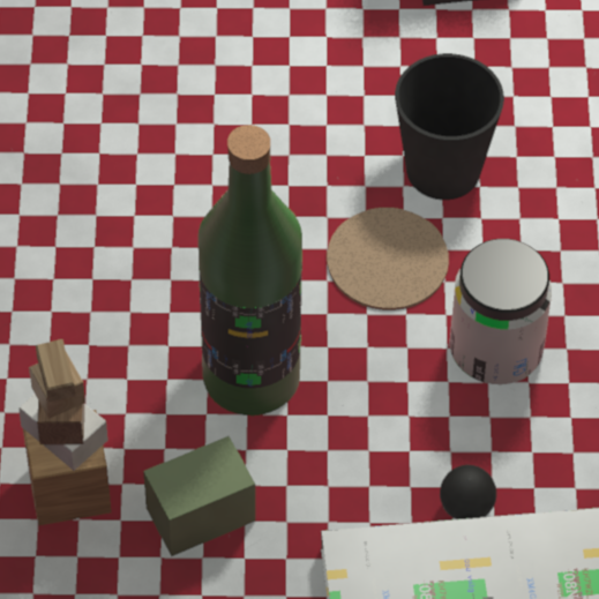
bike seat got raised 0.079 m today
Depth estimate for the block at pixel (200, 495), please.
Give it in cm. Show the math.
Actual size ≈ 7.9 cm
Endpoints: (151, 516), (250, 474)
Size in pixels = √((250 − 151)² + (516 − 474)²) = 108 px
Focal length ≈ 2880 px
Distance from the camera = focal length × actual size / size in pixels = 2880 × 7.9 / 108 = 210.7 cm
